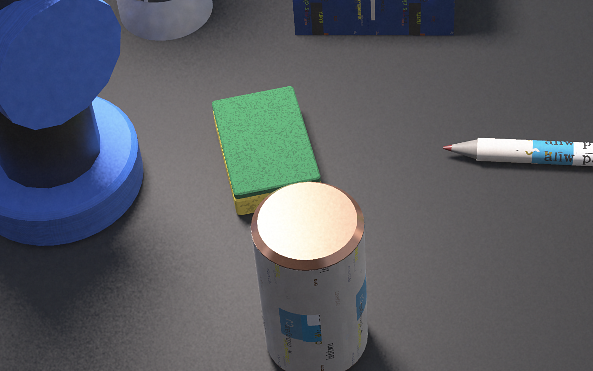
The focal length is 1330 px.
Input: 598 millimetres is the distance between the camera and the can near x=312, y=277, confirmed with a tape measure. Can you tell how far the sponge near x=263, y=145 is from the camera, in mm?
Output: 745 millimetres.
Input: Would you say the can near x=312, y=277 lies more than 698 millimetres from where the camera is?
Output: Nope.
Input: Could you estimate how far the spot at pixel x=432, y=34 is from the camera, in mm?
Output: 822 millimetres.
